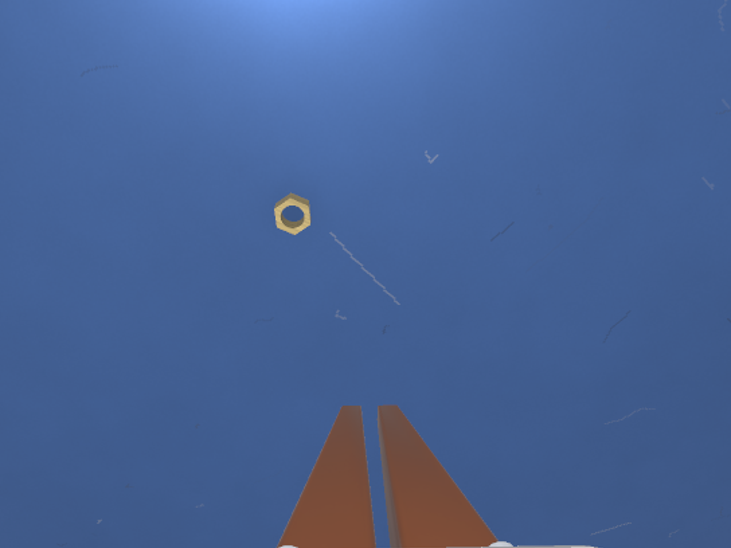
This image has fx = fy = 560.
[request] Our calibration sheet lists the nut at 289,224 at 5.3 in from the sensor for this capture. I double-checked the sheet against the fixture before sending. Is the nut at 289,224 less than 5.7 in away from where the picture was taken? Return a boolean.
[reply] true
